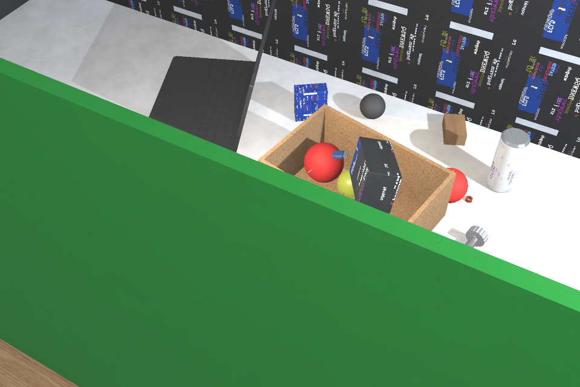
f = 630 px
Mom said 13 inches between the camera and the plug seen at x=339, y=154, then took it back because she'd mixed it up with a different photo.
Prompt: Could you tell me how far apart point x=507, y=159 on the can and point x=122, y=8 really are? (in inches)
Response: 43 inches or so.

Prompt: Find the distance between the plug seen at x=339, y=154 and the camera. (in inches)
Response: 48 inches.

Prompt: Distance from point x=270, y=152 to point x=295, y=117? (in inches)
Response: approx 10 inches

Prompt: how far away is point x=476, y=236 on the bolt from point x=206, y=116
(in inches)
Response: roughly 25 inches

